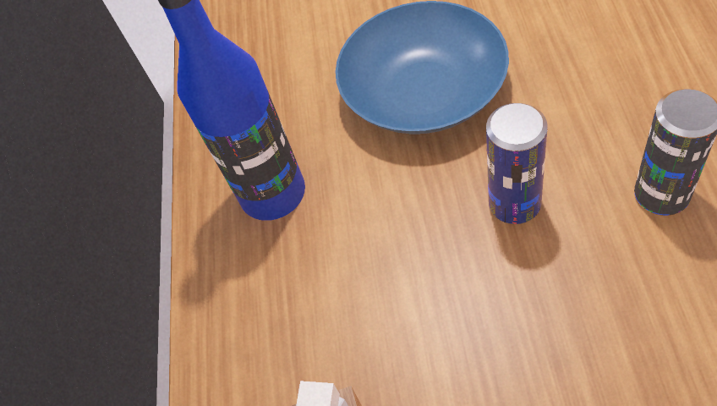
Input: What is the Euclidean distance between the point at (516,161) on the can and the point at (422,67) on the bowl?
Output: Roughly 264mm in a straight line.
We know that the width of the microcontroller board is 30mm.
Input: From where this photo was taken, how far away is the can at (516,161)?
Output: Around 645mm.
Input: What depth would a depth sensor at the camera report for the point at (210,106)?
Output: 636mm from the camera.
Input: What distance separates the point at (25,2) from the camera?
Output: The depth is 1158mm.
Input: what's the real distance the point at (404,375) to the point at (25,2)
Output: Around 886mm.
